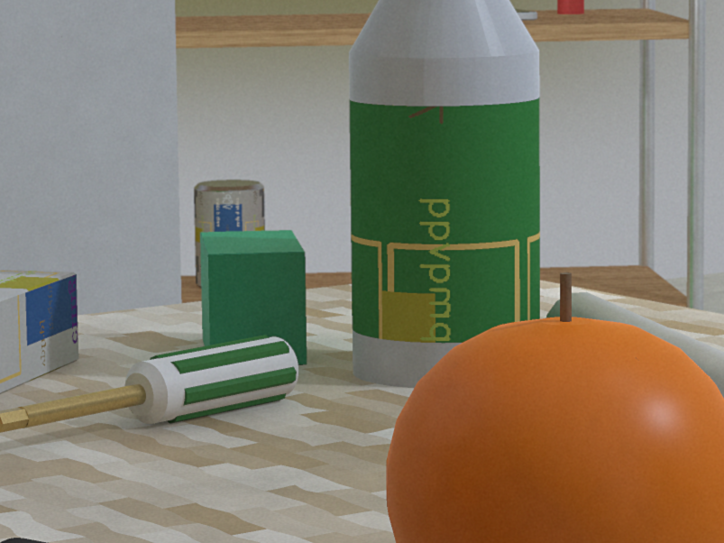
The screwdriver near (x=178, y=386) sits 84 centimetres from the camera.
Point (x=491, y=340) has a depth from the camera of 58.7 centimetres.
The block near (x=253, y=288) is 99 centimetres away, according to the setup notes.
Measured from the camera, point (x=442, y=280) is 94.2 centimetres away.
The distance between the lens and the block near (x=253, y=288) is 99 centimetres.
